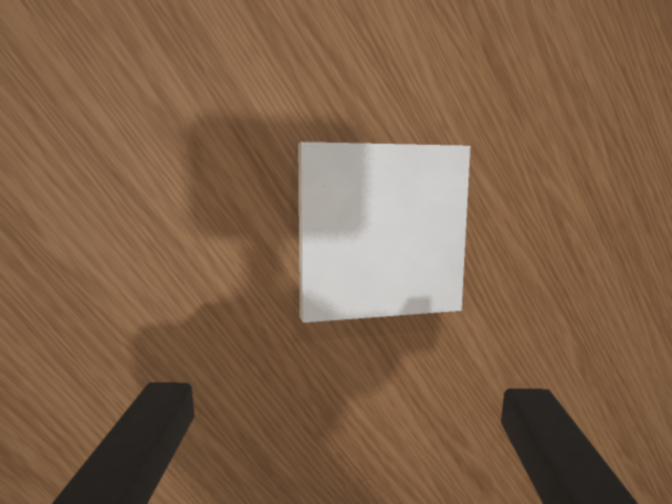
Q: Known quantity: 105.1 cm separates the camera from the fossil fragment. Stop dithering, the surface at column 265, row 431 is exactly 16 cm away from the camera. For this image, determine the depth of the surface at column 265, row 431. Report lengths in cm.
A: 16 cm
